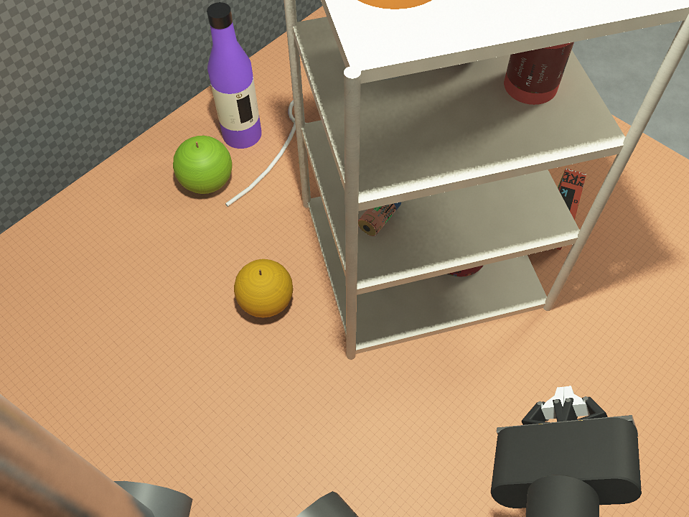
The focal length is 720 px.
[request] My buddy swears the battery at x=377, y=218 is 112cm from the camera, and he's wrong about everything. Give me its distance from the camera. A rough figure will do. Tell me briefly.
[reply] I'd say 78cm.
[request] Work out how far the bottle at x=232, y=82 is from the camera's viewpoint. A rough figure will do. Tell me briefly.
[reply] The depth is 97cm.
